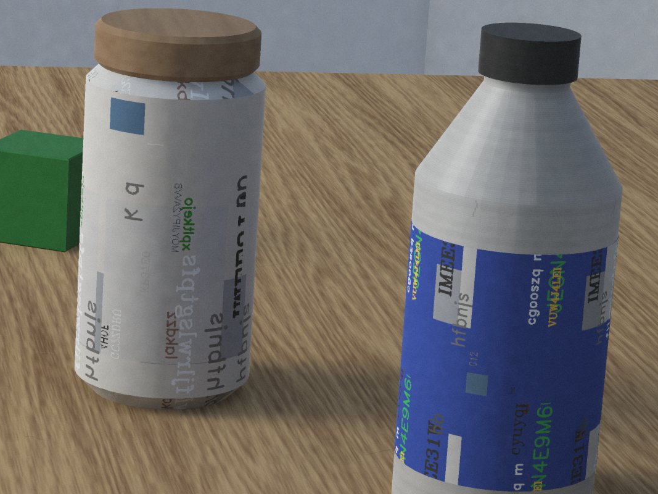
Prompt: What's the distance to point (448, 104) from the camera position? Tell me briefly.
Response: The depth is 54.3 inches.

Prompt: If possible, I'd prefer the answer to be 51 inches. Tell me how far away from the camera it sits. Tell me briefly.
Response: Somewhere near 54.3 inches.

